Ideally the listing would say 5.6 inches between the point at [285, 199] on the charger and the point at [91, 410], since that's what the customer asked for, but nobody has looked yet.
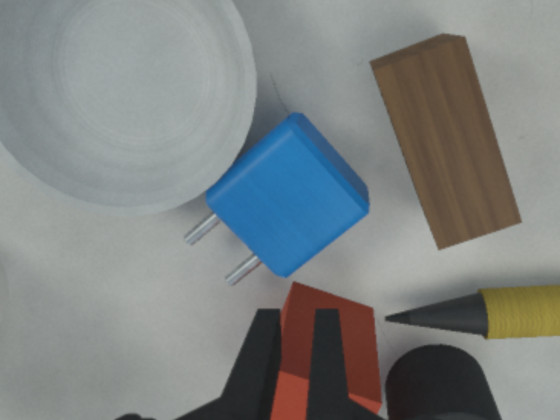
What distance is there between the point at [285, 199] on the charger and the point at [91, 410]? 5 inches
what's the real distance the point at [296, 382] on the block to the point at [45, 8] It comes to 5 inches.
